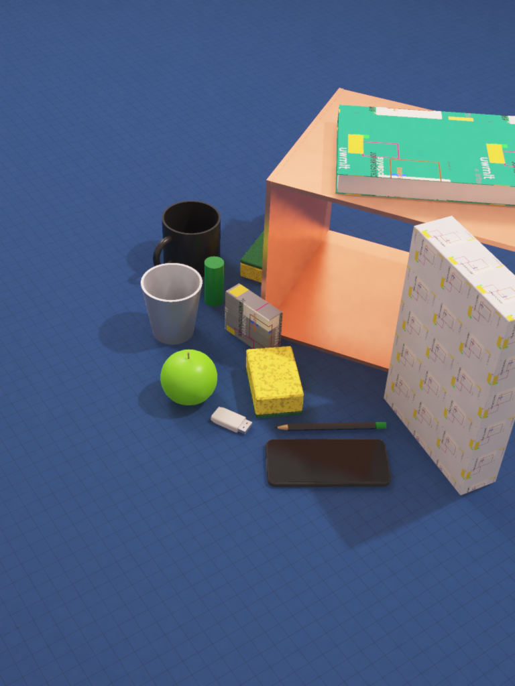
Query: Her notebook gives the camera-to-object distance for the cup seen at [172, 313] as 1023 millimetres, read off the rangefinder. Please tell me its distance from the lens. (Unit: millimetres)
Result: 1023 millimetres
